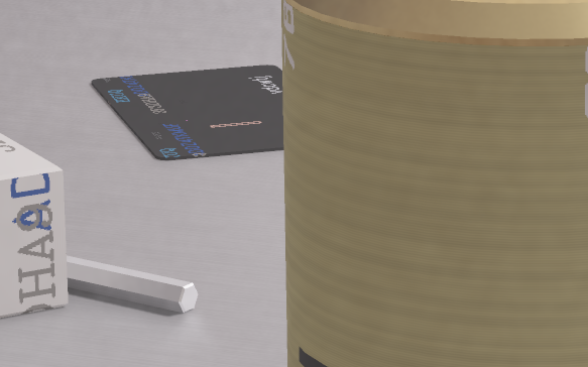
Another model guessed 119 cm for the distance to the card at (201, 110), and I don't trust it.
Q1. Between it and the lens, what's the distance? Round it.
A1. ~76 cm

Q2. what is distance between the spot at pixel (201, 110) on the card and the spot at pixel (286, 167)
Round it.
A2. ~34 cm

